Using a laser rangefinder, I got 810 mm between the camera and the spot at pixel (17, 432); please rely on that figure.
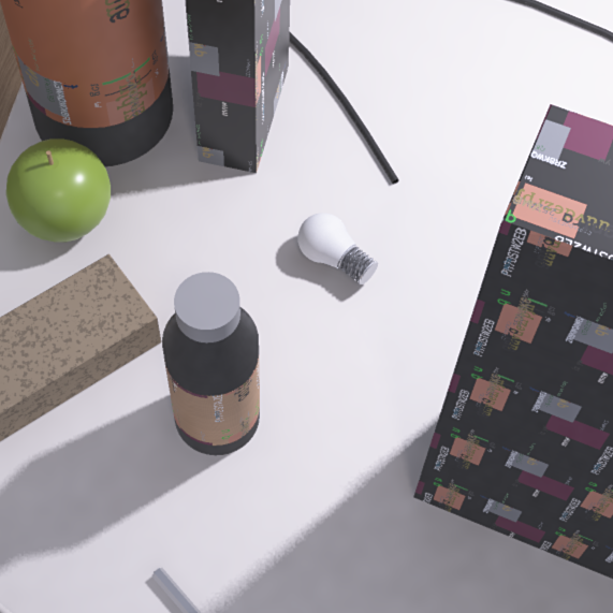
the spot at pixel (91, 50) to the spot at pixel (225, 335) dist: 236 mm
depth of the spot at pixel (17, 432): 810 mm
